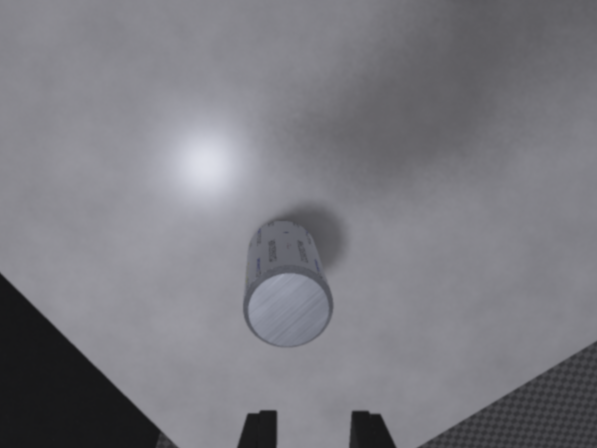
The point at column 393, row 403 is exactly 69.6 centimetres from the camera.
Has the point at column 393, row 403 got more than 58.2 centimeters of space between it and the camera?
yes
